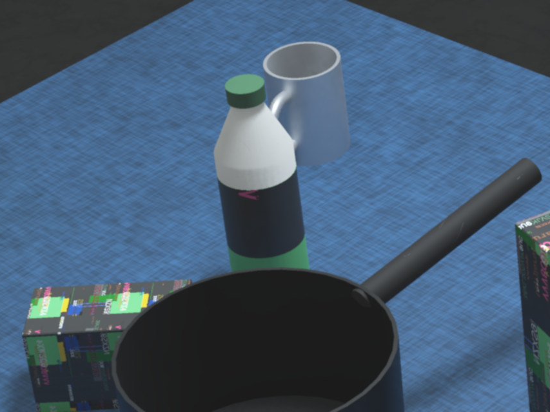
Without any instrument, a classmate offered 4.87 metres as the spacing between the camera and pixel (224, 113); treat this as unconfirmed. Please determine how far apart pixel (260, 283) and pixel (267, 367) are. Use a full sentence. The 3D distance between pixel (260, 283) and pixel (267, 367) comes to 0.07 metres.
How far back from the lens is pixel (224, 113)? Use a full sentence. The distance between the lens and pixel (224, 113) is 2.32 metres.
